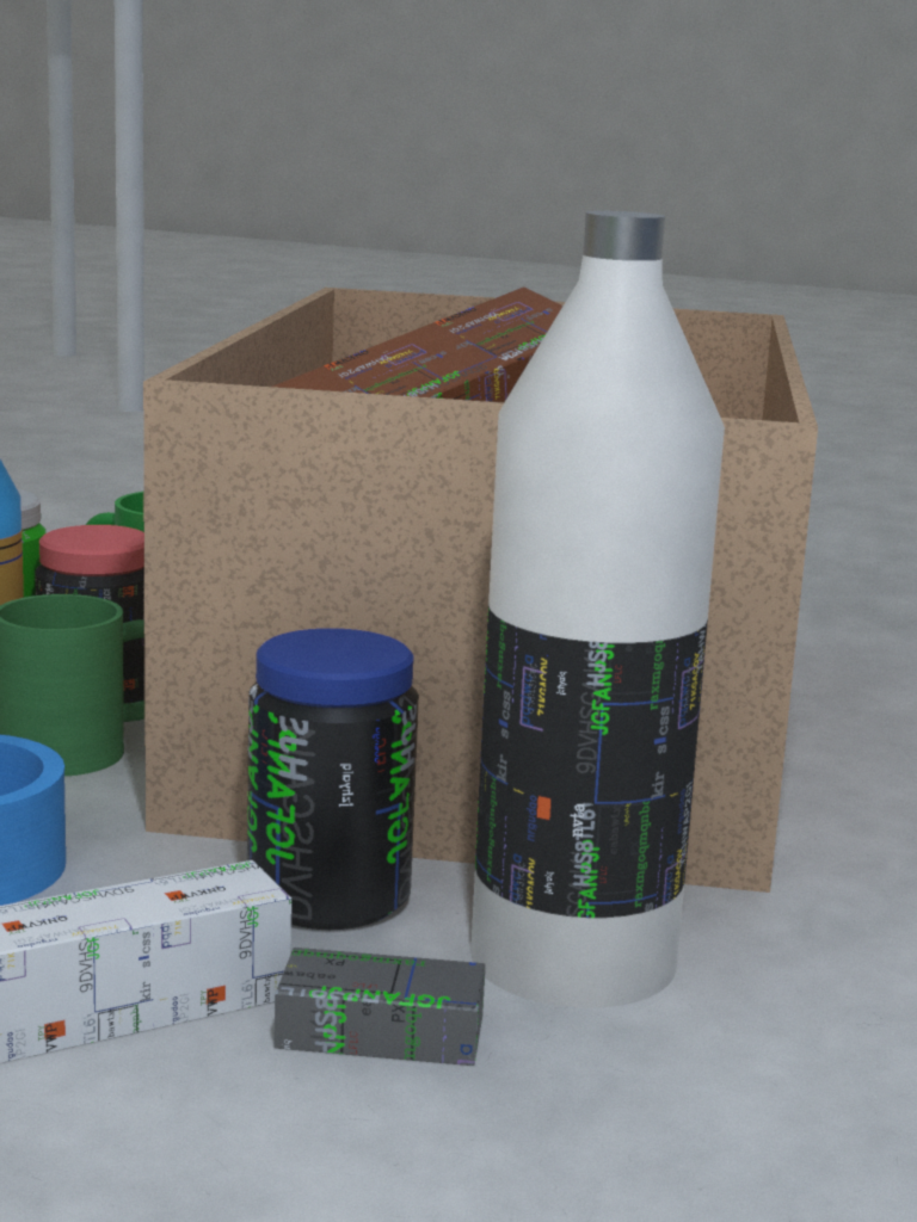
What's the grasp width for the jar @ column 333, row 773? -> 7.2 cm
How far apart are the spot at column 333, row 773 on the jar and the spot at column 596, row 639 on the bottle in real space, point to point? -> 14 cm
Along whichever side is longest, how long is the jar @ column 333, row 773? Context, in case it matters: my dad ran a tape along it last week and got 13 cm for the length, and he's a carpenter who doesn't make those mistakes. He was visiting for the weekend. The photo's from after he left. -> 13 cm
